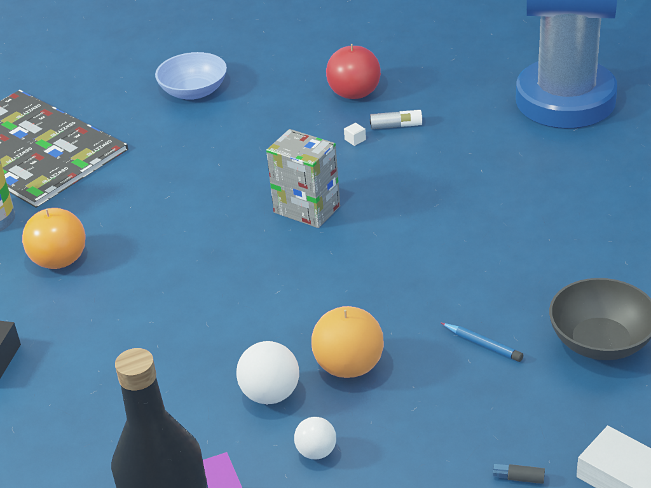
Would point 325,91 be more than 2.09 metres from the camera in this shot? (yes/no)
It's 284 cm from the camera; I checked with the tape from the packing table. Yes.
